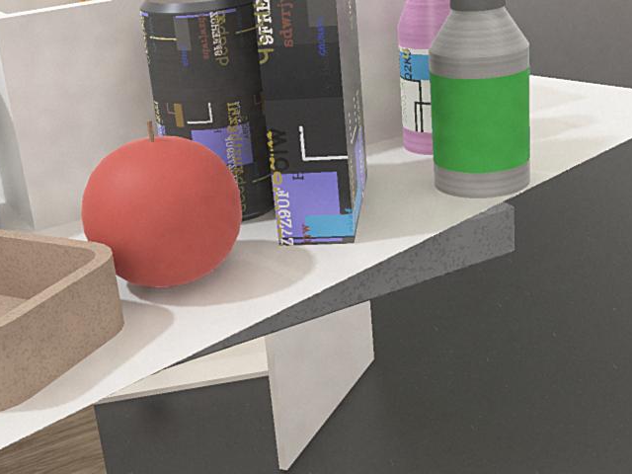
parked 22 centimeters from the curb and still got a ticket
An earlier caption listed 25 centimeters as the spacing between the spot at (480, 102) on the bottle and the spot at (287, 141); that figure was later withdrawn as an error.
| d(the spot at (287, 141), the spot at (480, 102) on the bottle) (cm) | 11 |
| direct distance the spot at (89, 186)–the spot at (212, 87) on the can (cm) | 10 |
